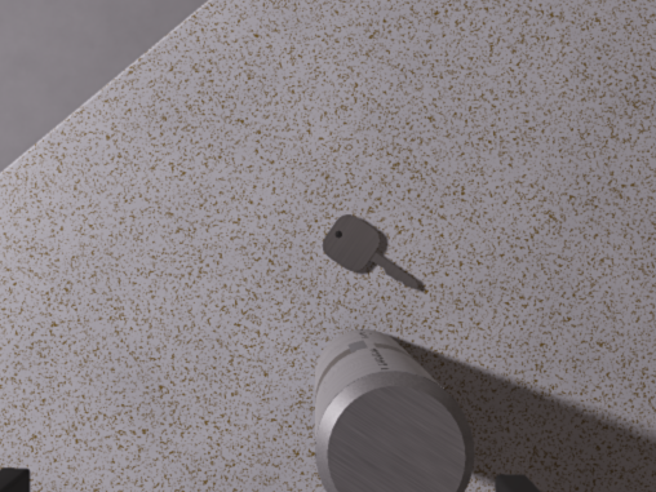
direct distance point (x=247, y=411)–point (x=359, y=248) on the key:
11 cm.
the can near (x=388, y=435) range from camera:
20 cm.
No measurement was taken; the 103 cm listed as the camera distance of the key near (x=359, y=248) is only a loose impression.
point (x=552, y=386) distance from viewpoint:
34 cm.
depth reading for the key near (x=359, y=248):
33 cm.
